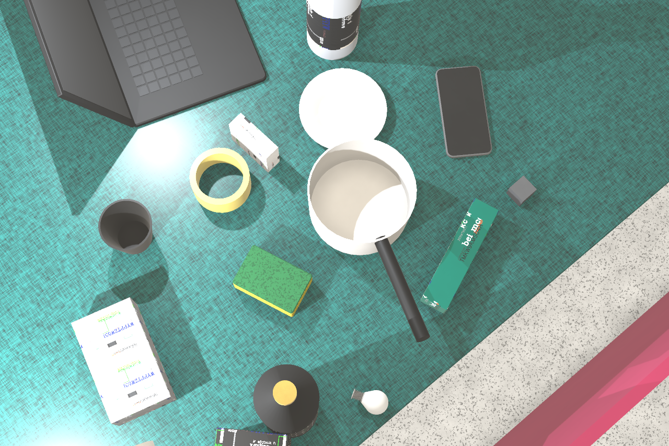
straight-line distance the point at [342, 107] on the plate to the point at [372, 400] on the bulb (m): 0.49
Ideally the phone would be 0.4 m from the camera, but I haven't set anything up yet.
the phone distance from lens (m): 1.64
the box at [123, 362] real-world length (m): 0.17
